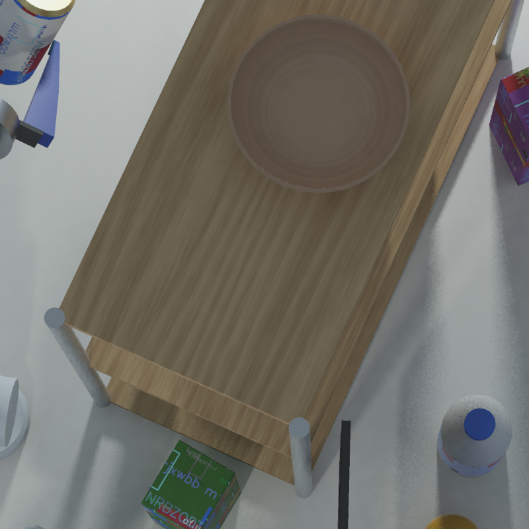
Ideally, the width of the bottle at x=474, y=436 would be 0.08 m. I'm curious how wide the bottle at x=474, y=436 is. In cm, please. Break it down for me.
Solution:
Distance from the camera ~ 283.8 cm
Edge pixels: (443, 420), (505, 451)
Span in the image = sqrt((505 - 443)**2 + (451 - 420)**2) = 69 px
Focal length ~ 2920 px
Actual span = distance from the camera * span in the image / focal length = 283.8 * 69 / 2920 = 6.7 cm
